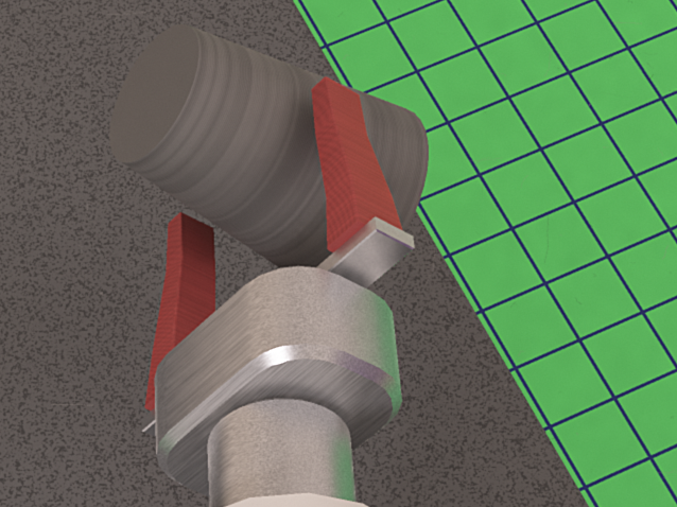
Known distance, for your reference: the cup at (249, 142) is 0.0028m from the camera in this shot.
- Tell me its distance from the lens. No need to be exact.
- That 0.0028m doesn't fit this picture. I'd estimate 0.78m.
